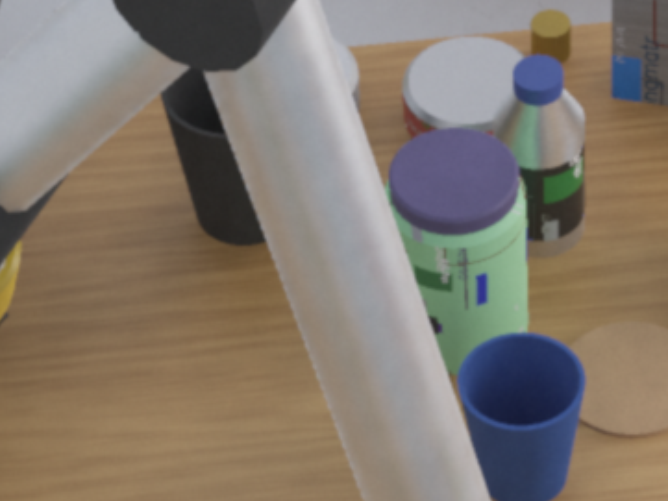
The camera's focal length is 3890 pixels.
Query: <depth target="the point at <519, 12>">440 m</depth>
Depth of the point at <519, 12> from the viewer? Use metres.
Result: I think there's been a mix-up: it looks like 3.39 m, not 440 m.
